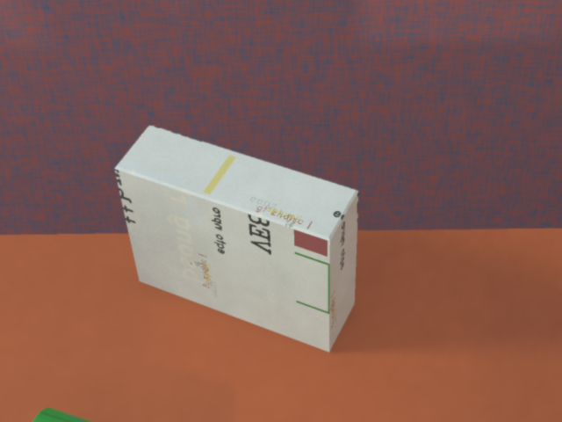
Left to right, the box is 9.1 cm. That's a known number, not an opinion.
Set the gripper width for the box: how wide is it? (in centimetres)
9.1 centimeters, going by the figure you gave.

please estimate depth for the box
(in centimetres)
35 centimeters.

